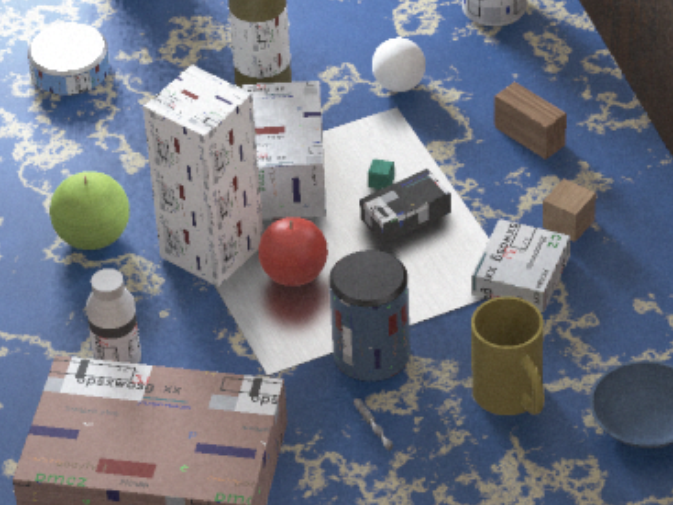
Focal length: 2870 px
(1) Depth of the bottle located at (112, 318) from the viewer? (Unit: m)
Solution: 2.69 metres
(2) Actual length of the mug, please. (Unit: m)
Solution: 0.11 metres
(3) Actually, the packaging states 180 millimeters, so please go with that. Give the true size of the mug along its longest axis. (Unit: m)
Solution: 0.18 metres
